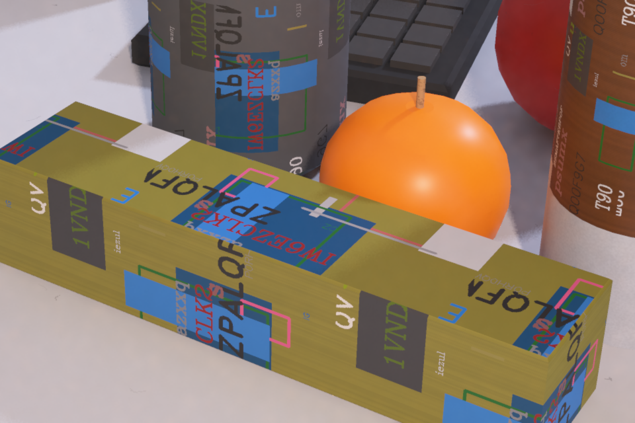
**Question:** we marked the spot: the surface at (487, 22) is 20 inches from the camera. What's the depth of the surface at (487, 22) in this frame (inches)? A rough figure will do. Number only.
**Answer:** 20

